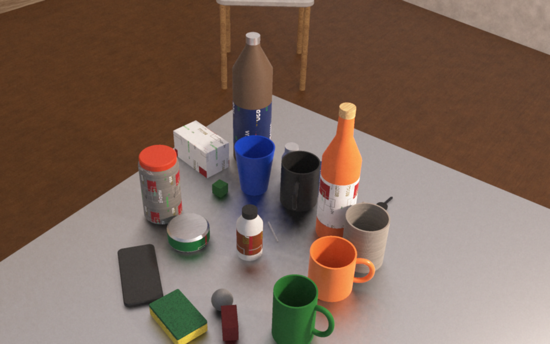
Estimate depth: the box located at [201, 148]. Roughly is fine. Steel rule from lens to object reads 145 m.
About 145 cm, going by the photo. Is 145 m a typo?
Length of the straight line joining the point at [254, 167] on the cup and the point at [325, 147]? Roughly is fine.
27 cm.
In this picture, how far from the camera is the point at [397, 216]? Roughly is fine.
140 cm.
